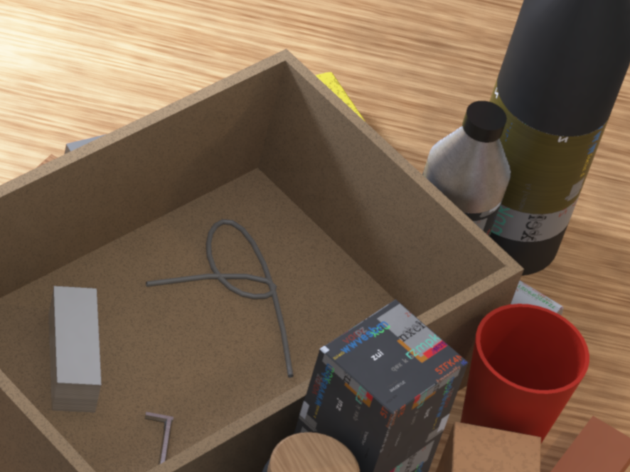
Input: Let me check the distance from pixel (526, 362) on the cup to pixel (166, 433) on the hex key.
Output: 0.27 m
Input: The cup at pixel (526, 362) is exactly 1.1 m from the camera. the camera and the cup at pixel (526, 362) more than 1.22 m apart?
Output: nope
